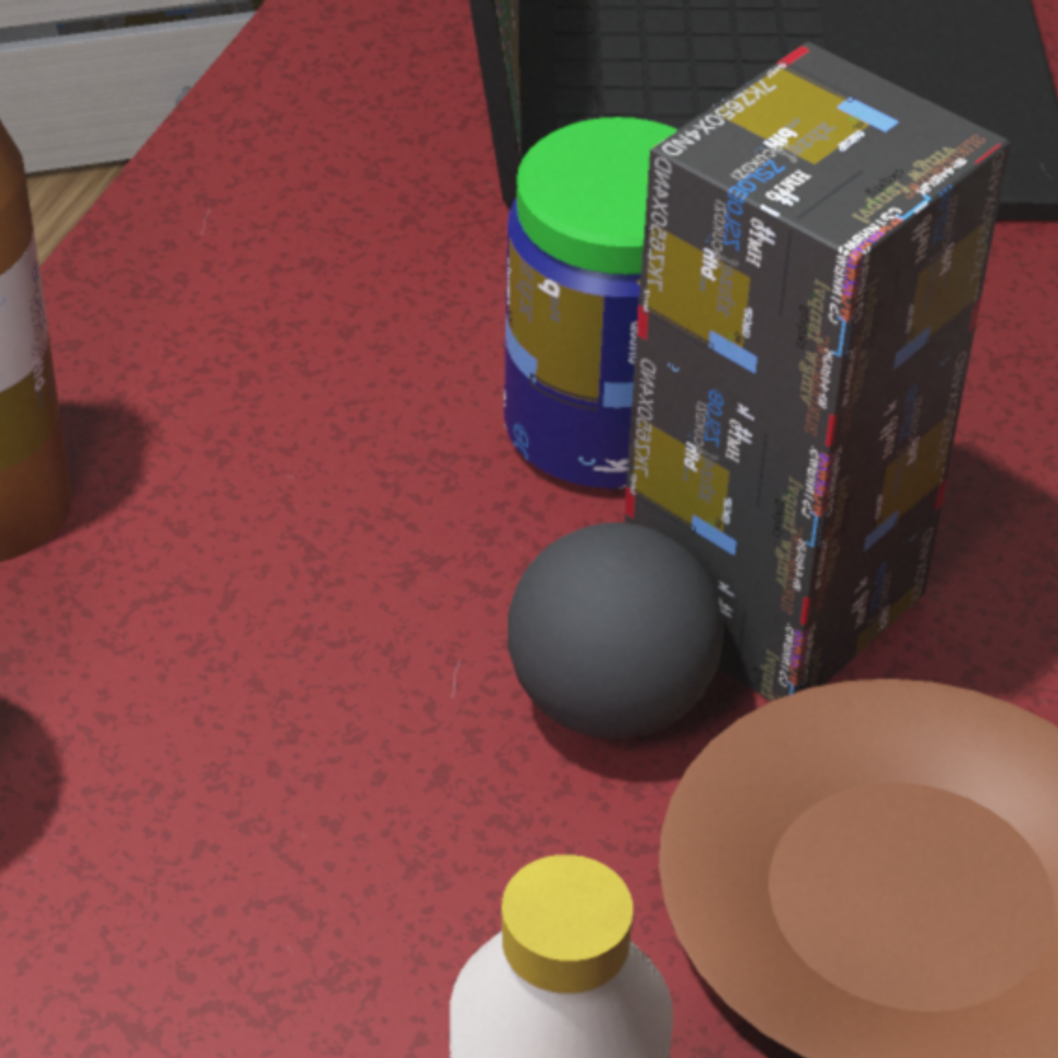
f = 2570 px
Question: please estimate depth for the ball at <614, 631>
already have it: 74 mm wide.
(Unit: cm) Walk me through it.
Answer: Actual size ≈ 7.4 cm, as given
Endpoints: (508, 630), (723, 630)
Size in pixels = 723 - 508 = 215 px
Distance from the camera = focal length × actual size / size in pixels = 2570 × 7.4 / 215 = 88.5 cm
